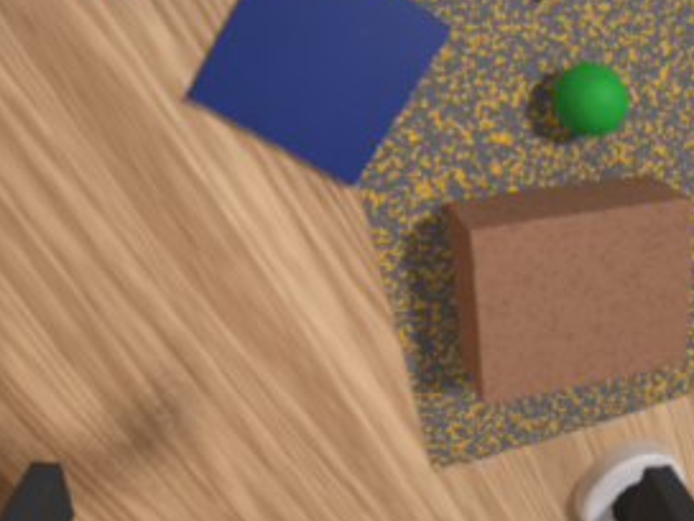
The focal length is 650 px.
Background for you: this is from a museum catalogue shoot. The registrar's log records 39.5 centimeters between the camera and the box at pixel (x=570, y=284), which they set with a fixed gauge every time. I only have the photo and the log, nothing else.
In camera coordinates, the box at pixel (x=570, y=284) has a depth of 39.5 centimeters.
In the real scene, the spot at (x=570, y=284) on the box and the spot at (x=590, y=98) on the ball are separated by 11.8 centimeters, point to point.
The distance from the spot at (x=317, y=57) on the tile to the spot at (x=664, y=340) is 30.1 centimeters.
